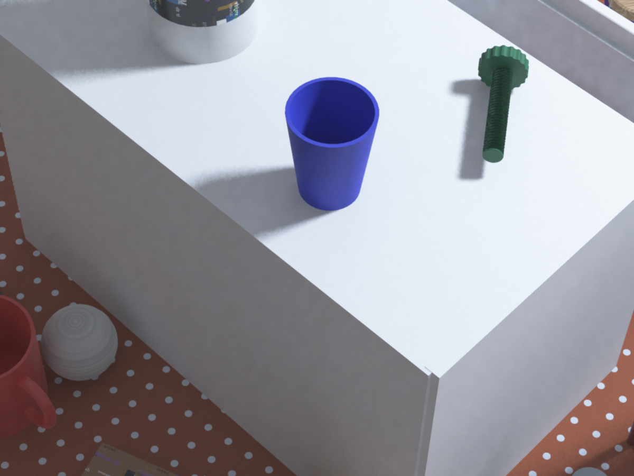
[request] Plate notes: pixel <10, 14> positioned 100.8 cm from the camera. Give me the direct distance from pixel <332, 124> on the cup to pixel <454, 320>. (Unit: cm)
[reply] 13.9
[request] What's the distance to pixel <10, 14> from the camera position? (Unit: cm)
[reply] 100.8
